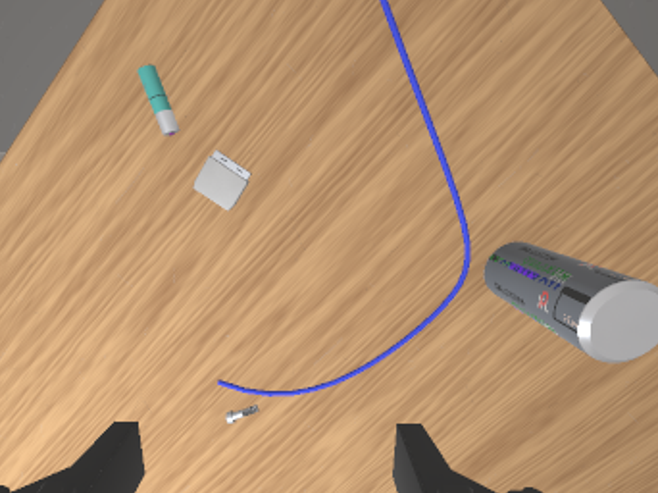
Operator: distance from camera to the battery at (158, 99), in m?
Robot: 0.305 m
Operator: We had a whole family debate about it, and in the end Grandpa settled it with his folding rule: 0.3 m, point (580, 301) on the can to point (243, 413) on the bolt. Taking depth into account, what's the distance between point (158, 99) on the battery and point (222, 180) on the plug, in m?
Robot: 0.076 m
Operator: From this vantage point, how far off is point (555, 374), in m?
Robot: 0.385 m
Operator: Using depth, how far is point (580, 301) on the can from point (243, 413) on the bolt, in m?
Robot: 0.3 m
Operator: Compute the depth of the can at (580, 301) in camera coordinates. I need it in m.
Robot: 0.237 m
